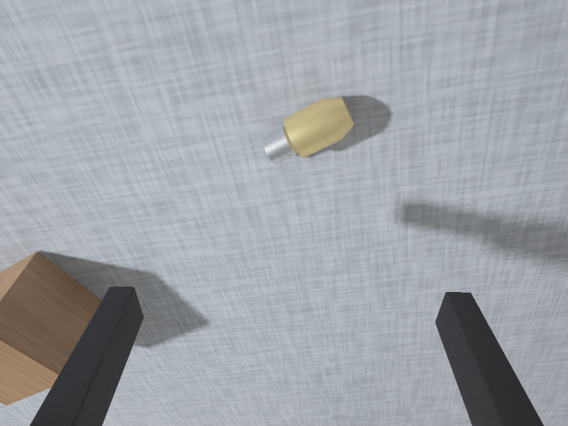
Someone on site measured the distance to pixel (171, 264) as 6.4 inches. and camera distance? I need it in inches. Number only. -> 6.4
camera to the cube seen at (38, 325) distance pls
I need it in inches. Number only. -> 5.7
